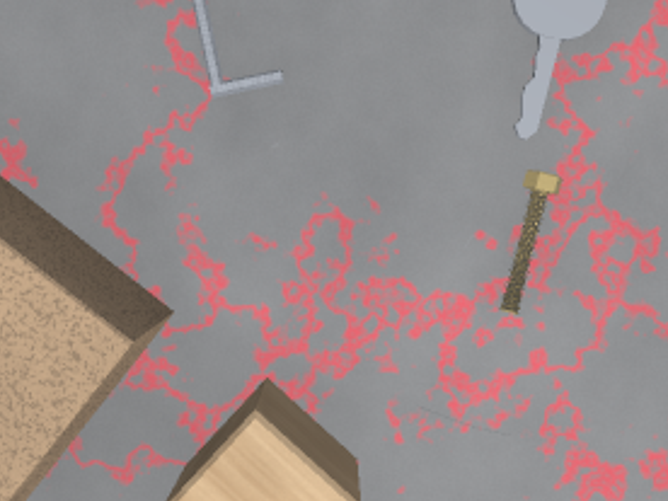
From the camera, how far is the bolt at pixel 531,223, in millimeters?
approximately 218 millimeters
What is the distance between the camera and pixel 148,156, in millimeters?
approximately 223 millimeters
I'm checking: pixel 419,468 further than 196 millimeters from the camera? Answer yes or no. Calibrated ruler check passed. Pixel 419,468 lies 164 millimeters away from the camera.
no
